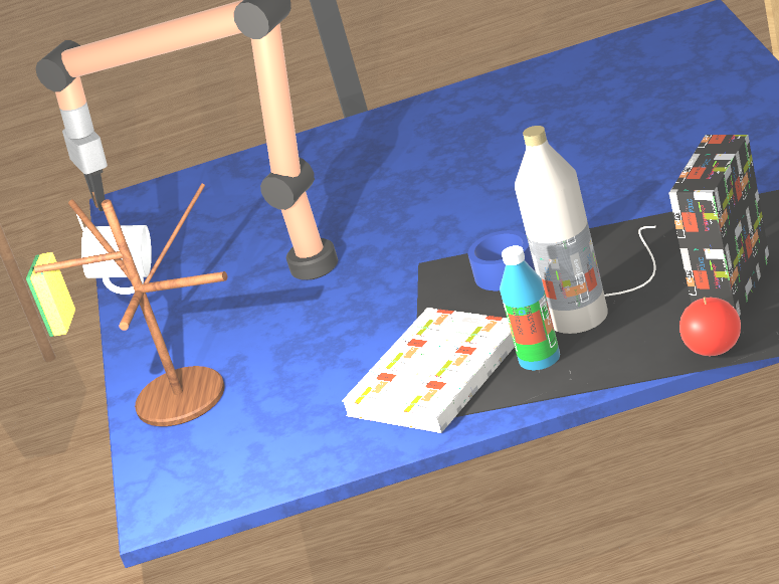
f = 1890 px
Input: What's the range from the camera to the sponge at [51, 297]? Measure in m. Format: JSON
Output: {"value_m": 2.74}
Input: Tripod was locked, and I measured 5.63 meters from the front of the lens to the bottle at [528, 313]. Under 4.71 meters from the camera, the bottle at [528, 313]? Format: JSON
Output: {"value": false}
